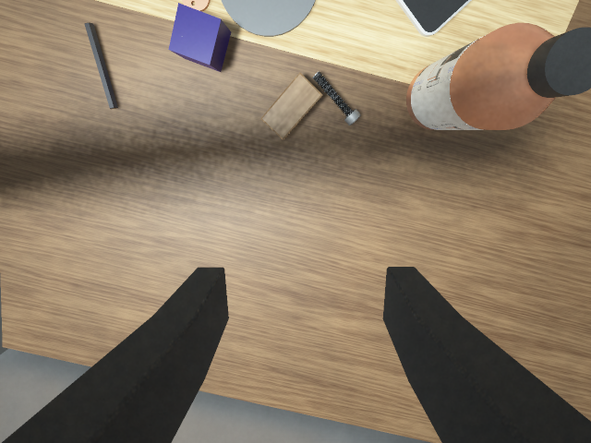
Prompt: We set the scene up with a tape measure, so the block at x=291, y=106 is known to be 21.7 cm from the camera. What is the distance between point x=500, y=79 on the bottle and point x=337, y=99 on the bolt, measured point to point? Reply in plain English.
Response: It comes to 11 cm.

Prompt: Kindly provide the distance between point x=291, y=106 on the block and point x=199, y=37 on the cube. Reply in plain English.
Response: 7 cm

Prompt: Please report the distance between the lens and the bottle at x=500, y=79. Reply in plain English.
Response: Depth: 13 cm.

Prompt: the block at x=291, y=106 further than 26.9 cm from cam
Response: No

